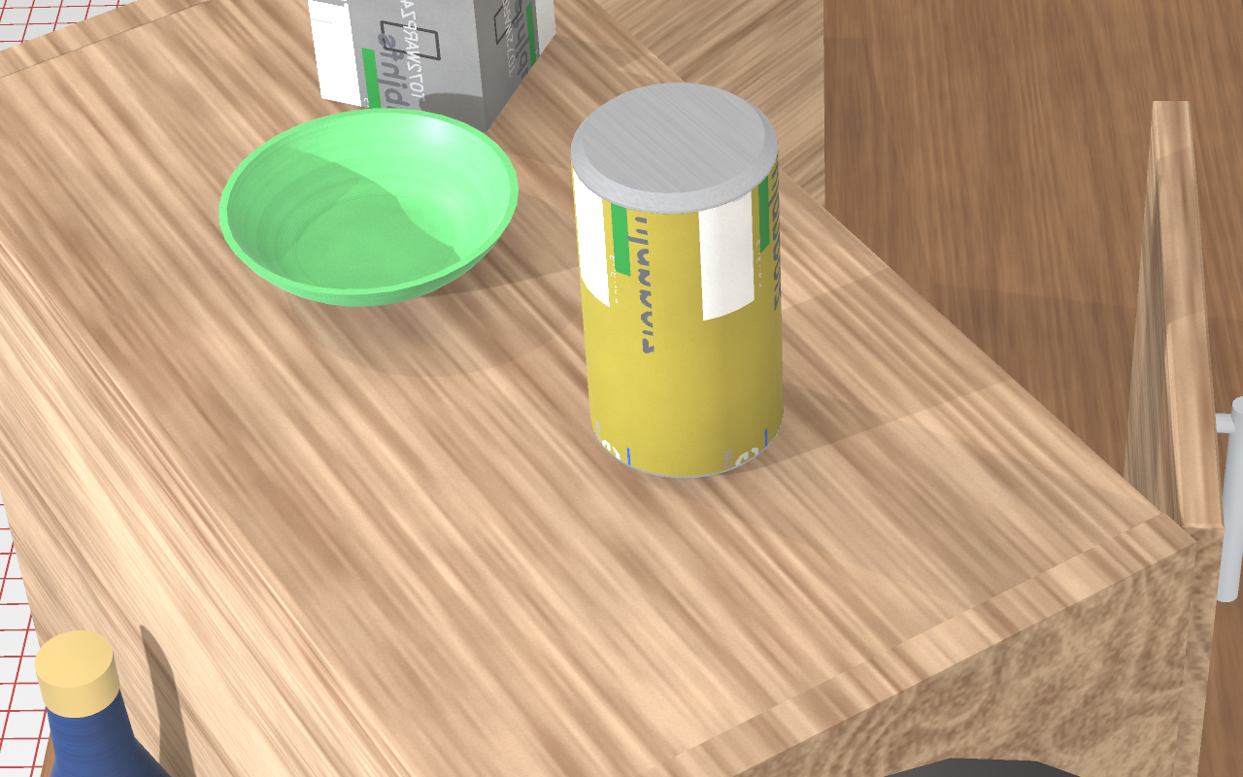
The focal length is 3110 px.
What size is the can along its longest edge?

I'd put the can at 13.3cm.

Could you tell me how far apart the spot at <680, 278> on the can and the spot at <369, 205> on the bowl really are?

Close to 21.2cm.

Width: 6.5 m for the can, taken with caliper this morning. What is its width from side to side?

About 6.5cm, going by the photo. Is 6.5 m a typo?

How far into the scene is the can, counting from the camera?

That's 98.4cm.

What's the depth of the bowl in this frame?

Looks like 116.1cm.

